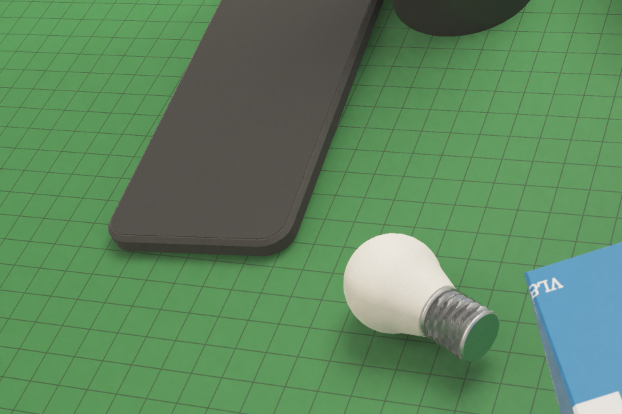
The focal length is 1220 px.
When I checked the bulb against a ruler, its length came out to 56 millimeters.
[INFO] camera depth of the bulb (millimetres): 410
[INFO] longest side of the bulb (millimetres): 56
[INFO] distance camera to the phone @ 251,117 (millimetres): 521
